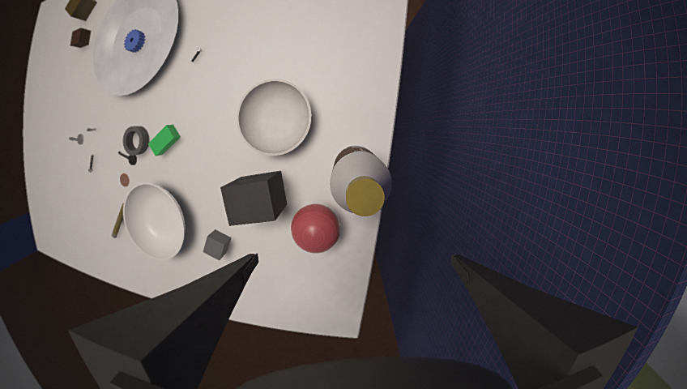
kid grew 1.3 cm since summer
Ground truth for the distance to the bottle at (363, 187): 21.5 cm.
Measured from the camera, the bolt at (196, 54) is 34.4 cm away.
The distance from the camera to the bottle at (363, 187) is 21.5 cm.
